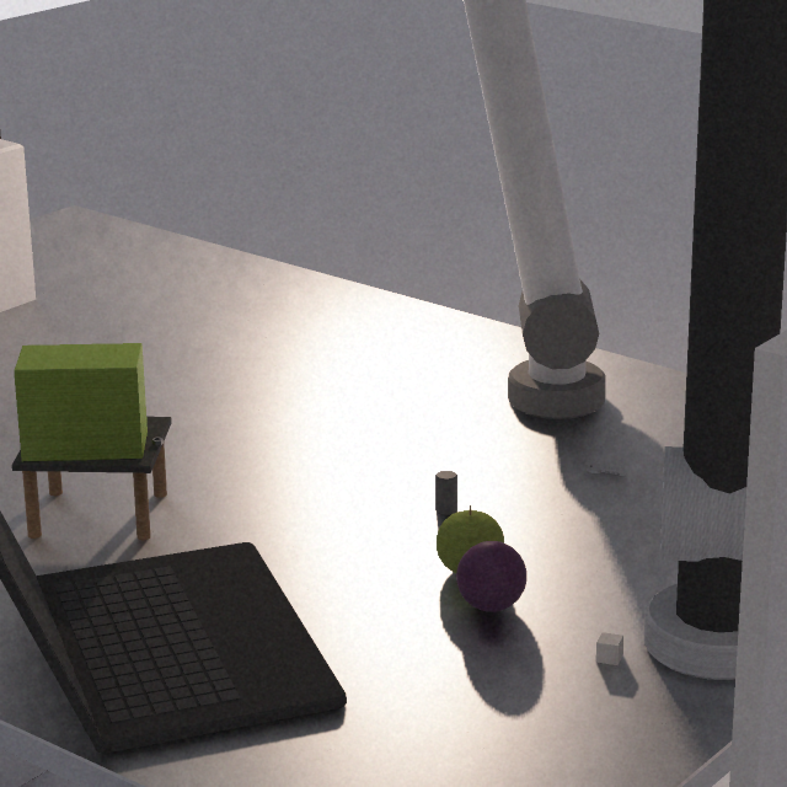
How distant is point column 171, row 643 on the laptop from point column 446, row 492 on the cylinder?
About 0.38 m, straight-line.
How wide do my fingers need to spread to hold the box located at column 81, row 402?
I'd put it at 0.12 m.
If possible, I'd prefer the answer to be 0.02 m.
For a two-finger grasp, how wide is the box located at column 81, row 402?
0.12 m
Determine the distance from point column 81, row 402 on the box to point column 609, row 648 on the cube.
About 0.58 m apart.
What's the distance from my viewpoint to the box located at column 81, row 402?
It's about 2.1 m away.
